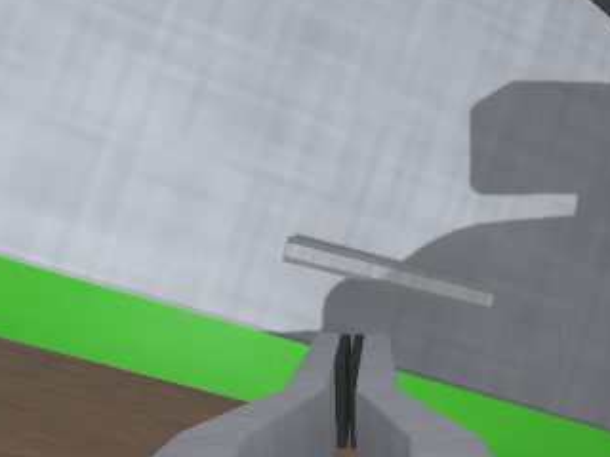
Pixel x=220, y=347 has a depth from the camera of 73.9 cm.
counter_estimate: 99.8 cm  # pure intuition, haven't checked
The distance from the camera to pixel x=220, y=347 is 73.9 cm.
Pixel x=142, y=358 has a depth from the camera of 74.1 cm.
